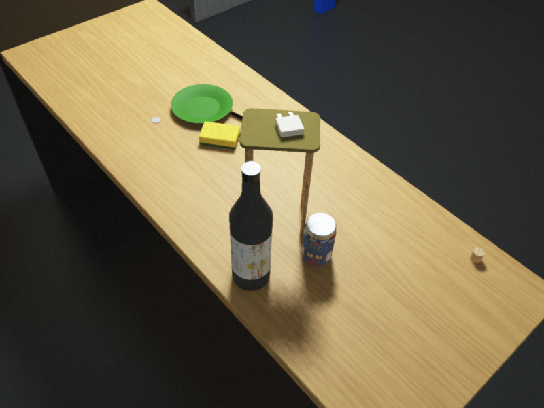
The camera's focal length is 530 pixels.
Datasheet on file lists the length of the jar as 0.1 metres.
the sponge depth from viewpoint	1.163 metres.
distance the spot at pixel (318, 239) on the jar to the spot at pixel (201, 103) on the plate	0.53 metres.
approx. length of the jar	0.1 metres.
